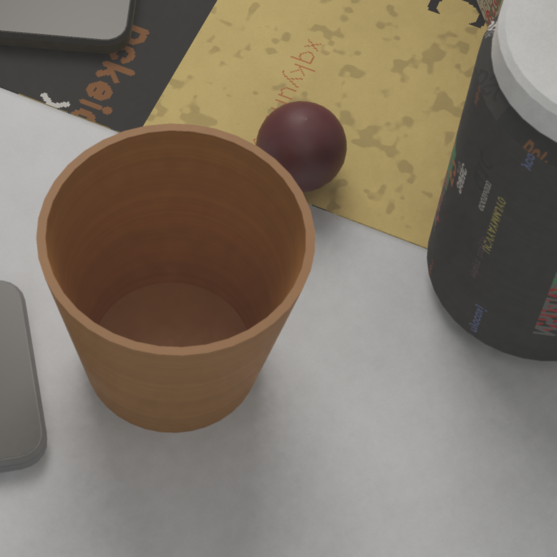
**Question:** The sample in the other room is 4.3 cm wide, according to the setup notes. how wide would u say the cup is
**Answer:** Roughly 8.8 cm.

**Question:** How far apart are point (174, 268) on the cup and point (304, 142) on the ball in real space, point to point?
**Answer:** Roughly 6.7 cm.

